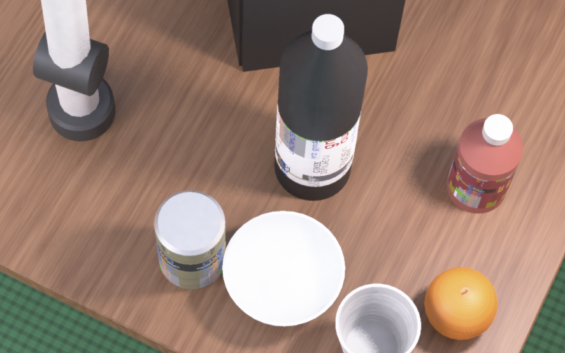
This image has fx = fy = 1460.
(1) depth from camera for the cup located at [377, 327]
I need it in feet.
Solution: 5.2
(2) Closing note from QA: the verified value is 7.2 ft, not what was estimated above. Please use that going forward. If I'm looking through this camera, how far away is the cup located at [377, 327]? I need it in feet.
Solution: 7.2
